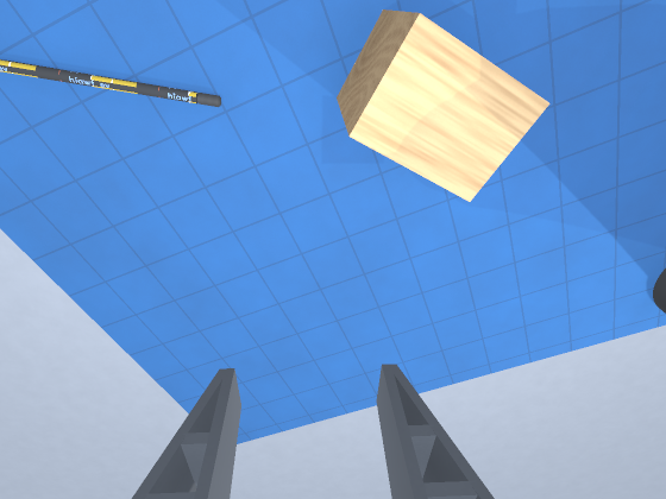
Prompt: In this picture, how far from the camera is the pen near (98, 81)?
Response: around 23.3 cm

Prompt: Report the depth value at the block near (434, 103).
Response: around 17.6 cm

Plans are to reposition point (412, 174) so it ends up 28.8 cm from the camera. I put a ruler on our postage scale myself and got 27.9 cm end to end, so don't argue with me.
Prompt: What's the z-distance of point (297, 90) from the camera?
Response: around 25 cm

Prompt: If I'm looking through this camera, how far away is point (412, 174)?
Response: around 28.6 cm

